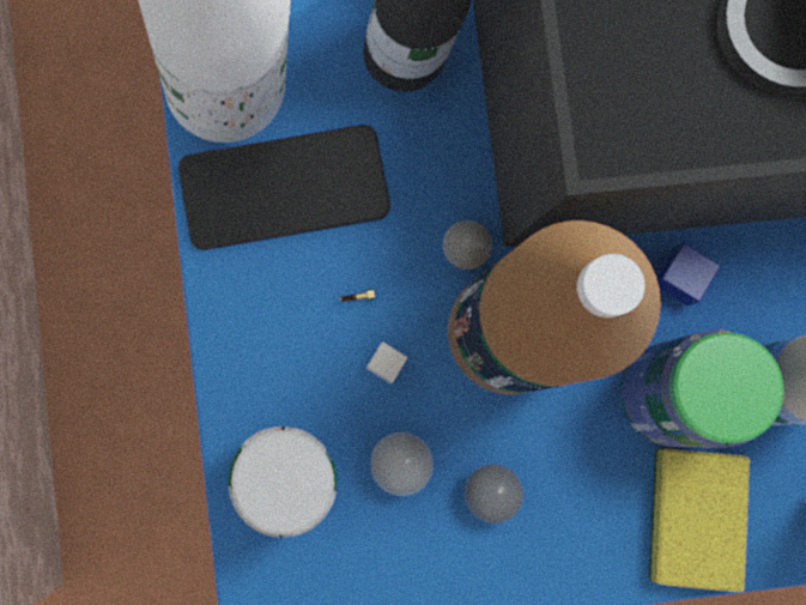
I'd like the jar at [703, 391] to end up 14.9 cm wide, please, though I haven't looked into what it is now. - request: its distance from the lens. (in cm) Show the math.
Actual size ≈ 7.0 cm
Endpoints: (701, 332), (701, 446)
Apparent size = 446 - 332 = 114 px
Focal length ≈ 1450 px
Depth = focal length · actual size / apparent size = 1450 · 7.0 / 114 = 89.0 cm
